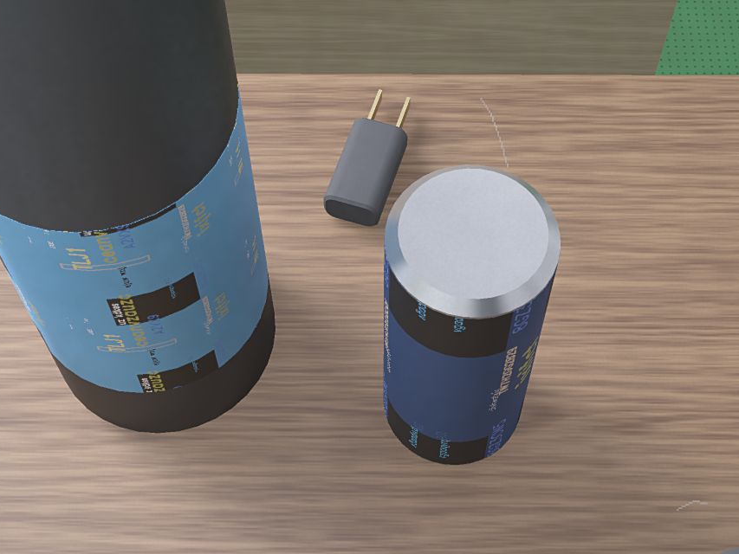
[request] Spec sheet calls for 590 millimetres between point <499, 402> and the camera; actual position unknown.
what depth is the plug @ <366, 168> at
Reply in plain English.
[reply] The depth is 544 millimetres.
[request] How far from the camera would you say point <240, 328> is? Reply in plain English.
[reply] 469 millimetres, roughly.
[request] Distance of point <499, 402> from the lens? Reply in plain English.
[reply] Somewhere near 451 millimetres.
